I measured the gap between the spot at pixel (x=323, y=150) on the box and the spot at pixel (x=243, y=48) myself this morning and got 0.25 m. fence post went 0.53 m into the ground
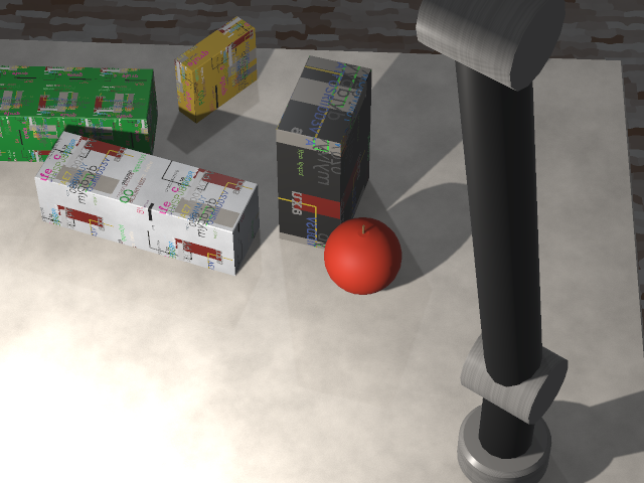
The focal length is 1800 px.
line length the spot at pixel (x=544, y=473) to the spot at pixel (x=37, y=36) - 1.65 m
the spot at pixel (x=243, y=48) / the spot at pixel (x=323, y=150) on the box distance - 0.25 m
